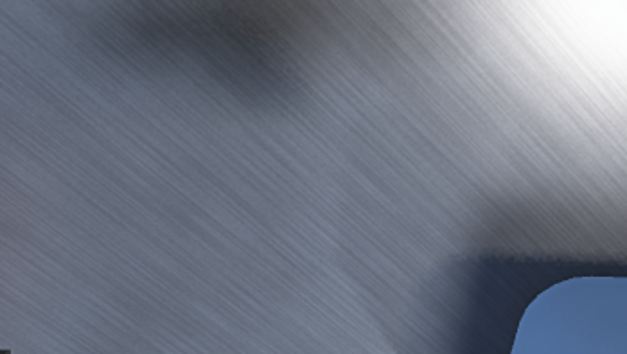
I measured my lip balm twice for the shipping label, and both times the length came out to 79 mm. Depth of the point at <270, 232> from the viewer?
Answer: 173 mm
